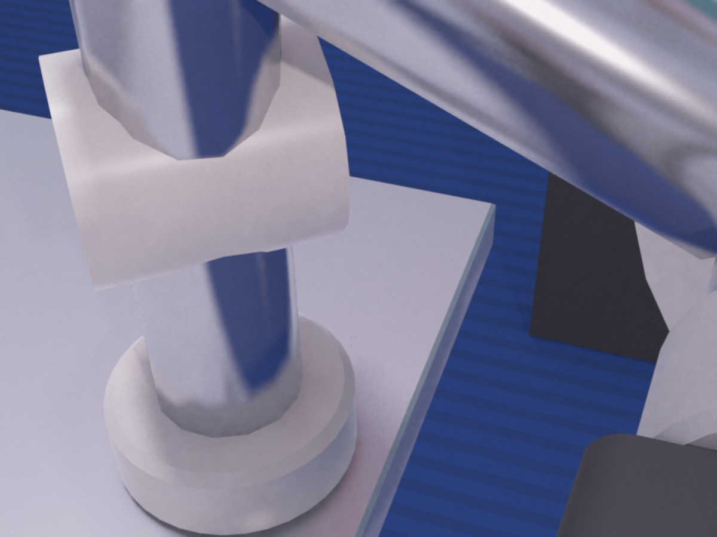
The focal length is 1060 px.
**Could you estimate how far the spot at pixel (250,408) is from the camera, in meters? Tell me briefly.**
It's about 0.374 meters away.

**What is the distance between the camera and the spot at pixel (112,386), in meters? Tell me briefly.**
0.402 meters or so.

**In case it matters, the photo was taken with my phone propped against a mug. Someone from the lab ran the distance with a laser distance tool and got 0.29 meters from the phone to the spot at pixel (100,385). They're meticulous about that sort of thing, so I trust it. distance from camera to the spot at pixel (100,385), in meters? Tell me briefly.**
It's 0.29 meters, as stated.

